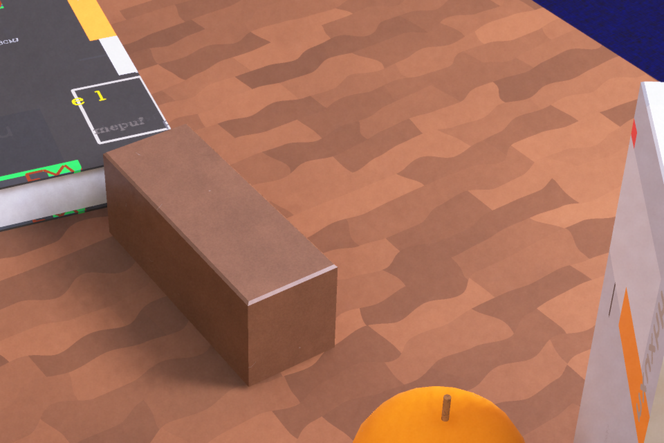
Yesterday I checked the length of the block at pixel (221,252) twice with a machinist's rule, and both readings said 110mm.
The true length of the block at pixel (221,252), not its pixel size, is 110mm.
